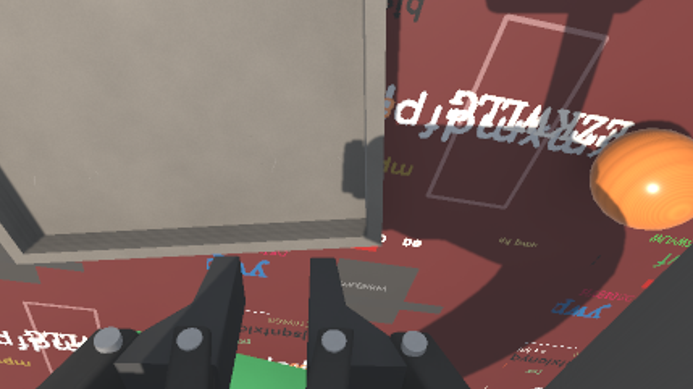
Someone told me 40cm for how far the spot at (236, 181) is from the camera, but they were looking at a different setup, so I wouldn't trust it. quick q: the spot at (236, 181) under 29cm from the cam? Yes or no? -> yes
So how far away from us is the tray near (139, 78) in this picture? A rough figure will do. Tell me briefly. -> 17cm, roughly.
